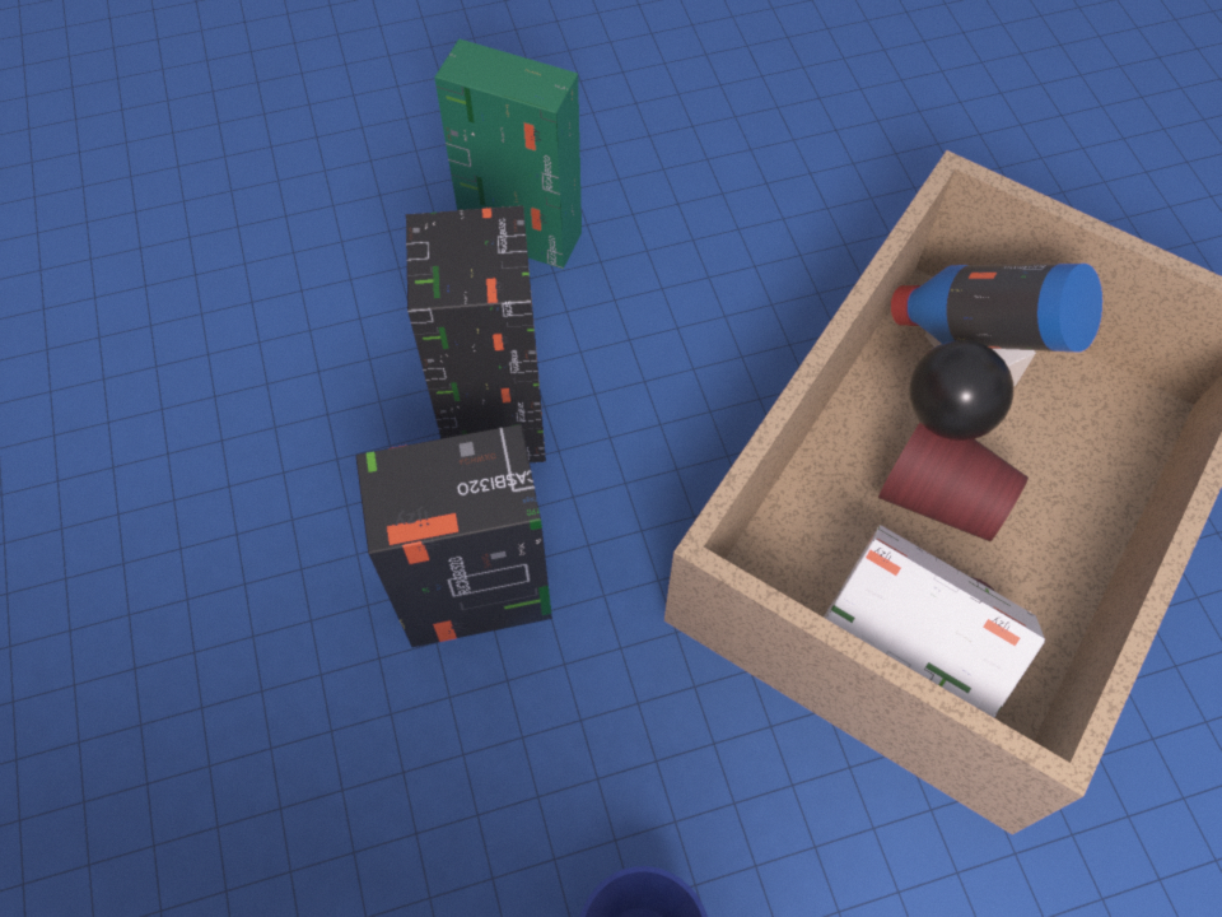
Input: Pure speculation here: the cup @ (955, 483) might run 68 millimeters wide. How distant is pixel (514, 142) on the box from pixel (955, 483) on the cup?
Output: about 389 millimeters
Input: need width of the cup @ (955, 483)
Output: about 82 millimeters
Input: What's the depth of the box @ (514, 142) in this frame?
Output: about 810 millimeters
